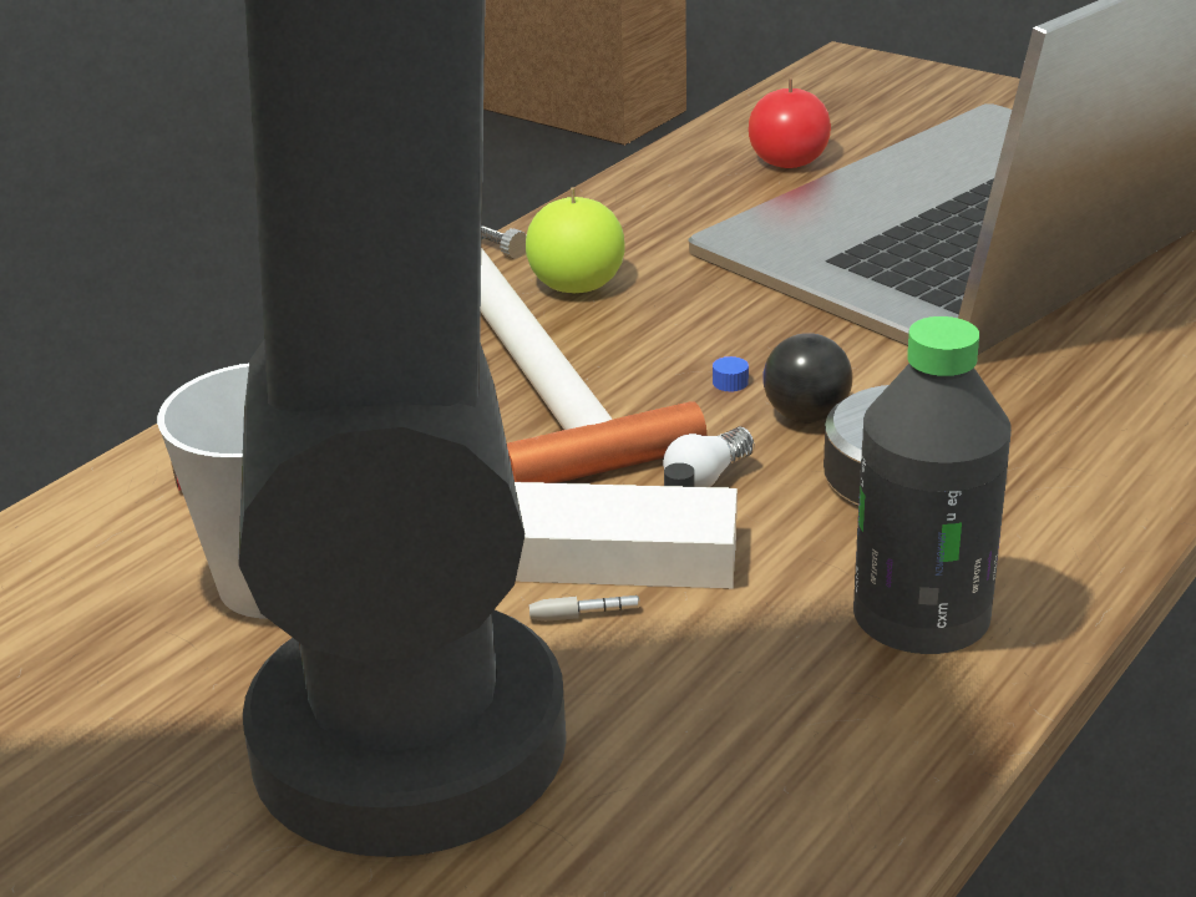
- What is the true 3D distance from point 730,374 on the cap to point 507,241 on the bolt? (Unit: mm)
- ~228 millimetres.
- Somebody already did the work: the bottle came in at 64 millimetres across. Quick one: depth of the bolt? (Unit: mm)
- ~1168 millimetres.
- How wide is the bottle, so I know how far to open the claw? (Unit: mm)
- 64 millimetres.
